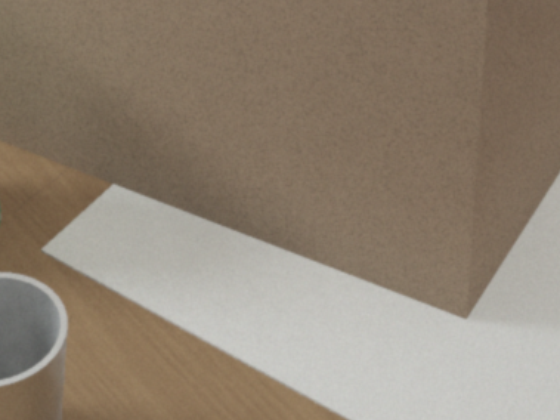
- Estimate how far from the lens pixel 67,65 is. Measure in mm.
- 1069 mm.
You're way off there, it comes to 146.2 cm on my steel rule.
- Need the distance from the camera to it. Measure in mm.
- Depth: 1462 mm.
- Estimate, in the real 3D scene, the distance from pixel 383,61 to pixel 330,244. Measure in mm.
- 187 mm
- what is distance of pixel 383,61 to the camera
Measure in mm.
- That's 1303 mm.
